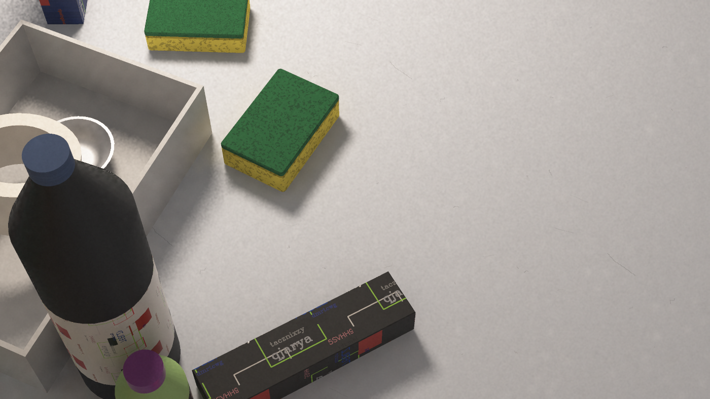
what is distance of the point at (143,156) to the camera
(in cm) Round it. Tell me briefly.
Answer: 107 cm or so.
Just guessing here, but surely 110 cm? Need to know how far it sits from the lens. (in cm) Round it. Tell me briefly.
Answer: Somewhere near 107 cm.
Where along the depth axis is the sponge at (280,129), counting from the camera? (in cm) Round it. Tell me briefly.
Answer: The depth is 105 cm.
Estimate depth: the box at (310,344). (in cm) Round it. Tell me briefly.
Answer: Roughly 93 cm.
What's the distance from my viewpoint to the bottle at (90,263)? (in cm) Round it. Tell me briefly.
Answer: Estimated at 74 cm.
